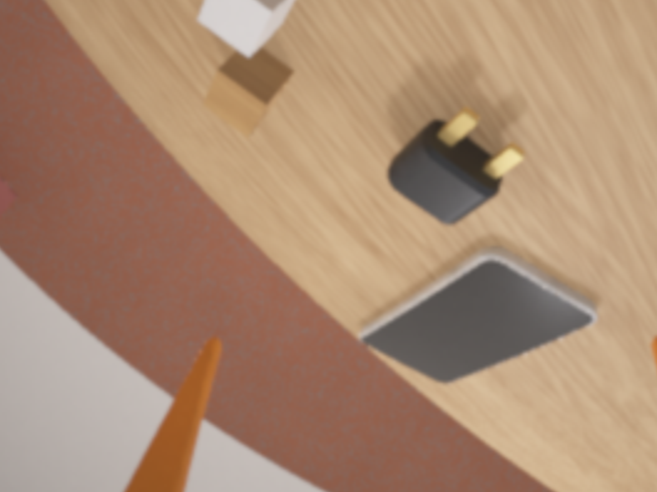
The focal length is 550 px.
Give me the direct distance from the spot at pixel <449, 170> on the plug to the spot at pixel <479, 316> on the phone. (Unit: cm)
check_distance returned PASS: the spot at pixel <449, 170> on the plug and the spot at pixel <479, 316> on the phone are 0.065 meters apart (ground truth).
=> 6.5 centimetres
